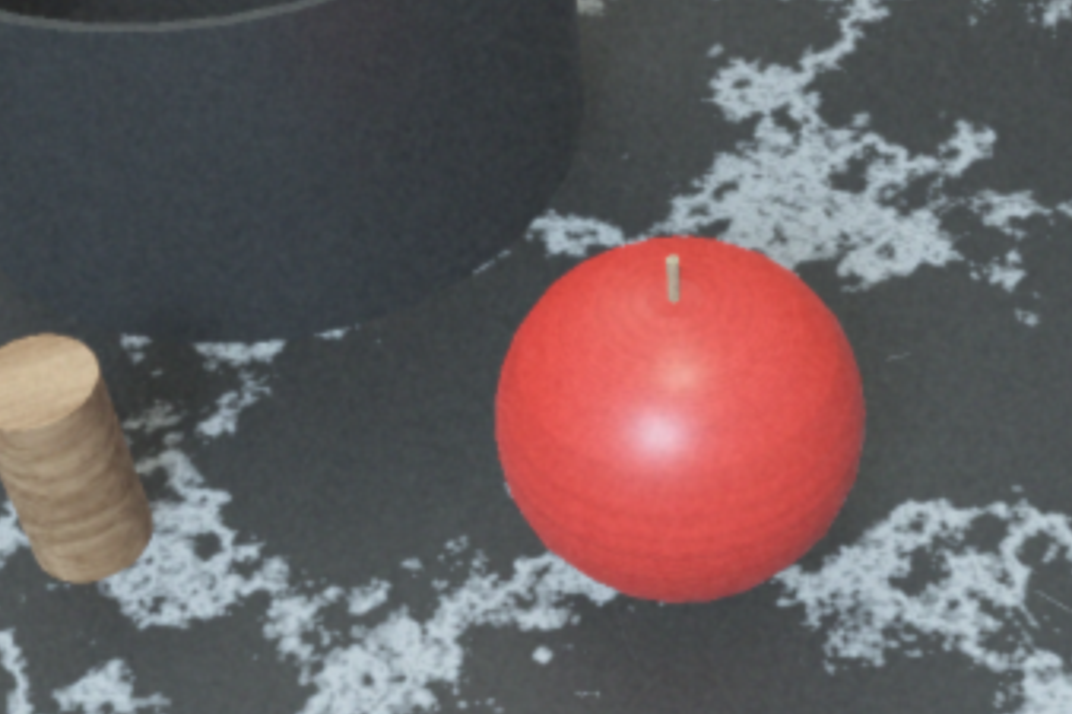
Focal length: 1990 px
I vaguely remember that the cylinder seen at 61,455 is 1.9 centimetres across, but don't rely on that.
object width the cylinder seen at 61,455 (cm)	2.5
